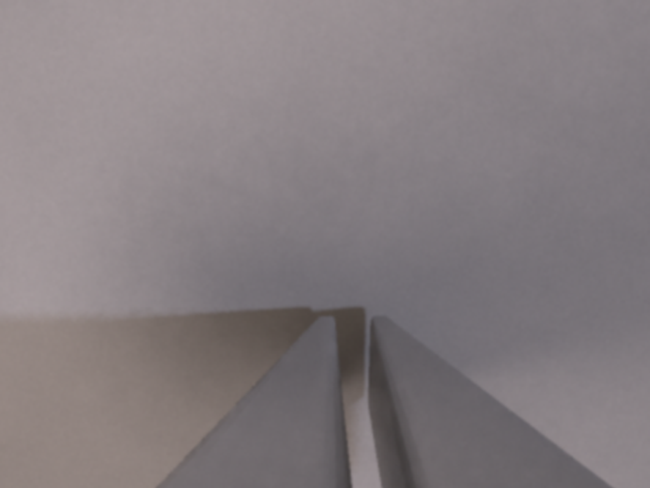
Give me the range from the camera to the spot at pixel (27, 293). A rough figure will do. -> 13 centimeters
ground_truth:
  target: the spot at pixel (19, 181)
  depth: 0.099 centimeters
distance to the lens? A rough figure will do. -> About 12 centimeters, going by the photo. Is 0.099 centimeters a typo?
